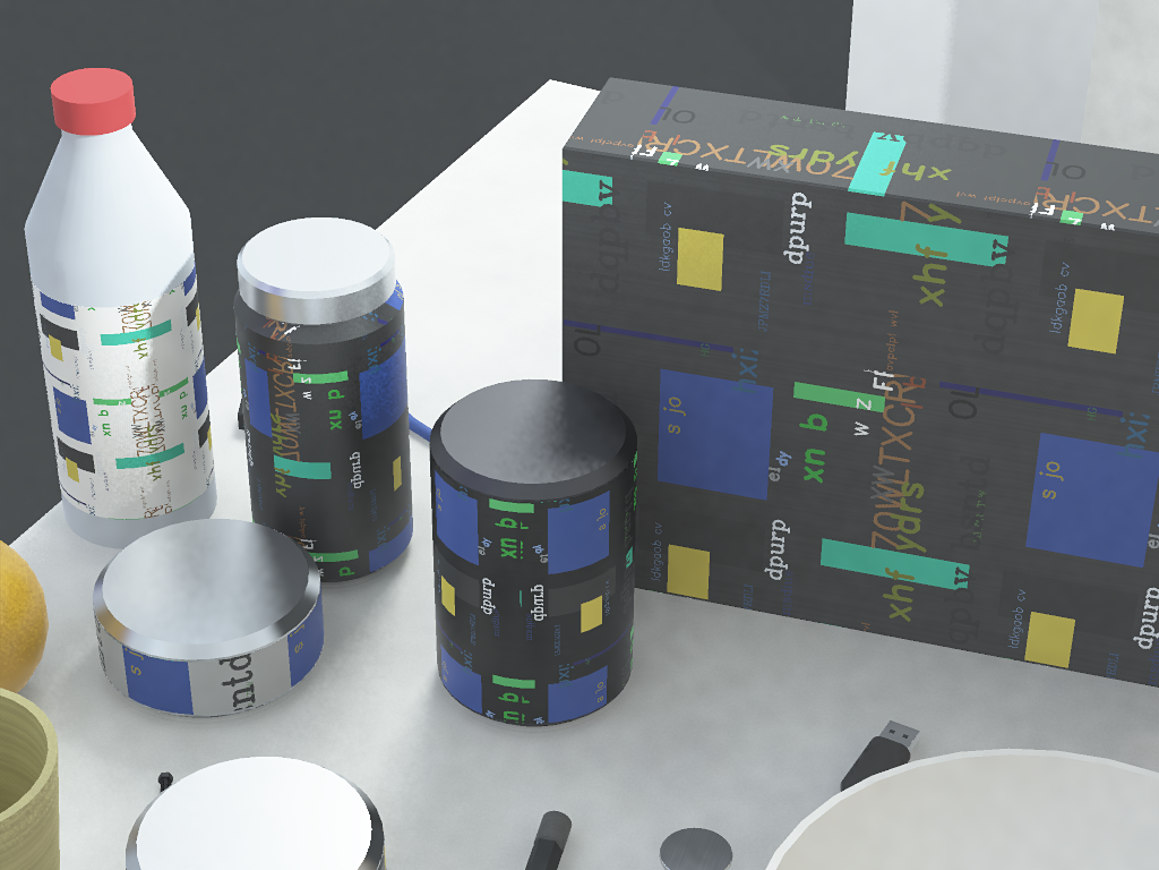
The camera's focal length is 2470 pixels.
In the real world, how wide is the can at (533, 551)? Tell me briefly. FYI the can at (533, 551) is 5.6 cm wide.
5.6 cm

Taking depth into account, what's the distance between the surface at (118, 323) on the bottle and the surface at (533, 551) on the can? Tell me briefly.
15.3 cm

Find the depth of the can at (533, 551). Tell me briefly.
The depth is 66.8 cm.

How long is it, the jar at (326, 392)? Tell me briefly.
11.2 cm end to end.

